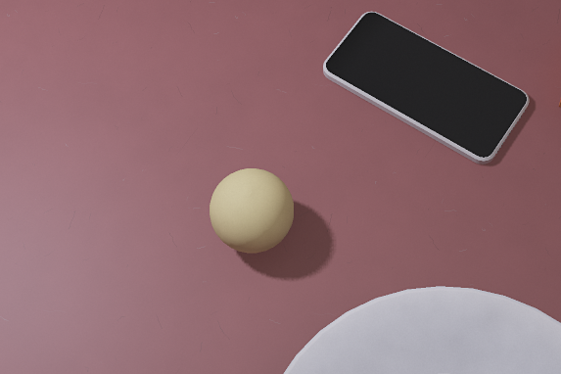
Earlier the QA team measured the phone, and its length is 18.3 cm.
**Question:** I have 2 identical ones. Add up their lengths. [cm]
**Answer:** 36.6 cm

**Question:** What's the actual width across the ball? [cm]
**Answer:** approximately 6.9 cm

